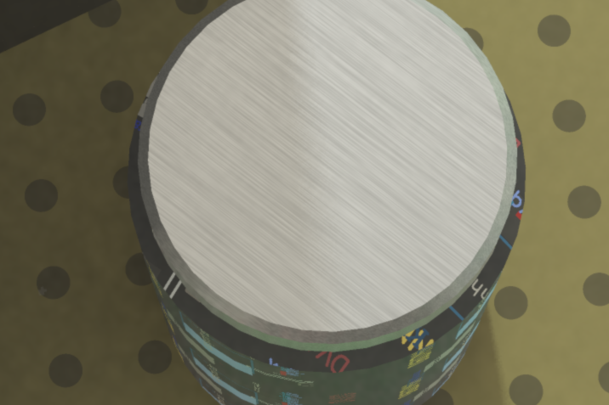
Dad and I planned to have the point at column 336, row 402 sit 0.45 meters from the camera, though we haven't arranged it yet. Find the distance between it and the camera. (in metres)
I'd estimate 0.571 meters.
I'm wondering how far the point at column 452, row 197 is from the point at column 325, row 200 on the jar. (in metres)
About 0.023 meters apart.
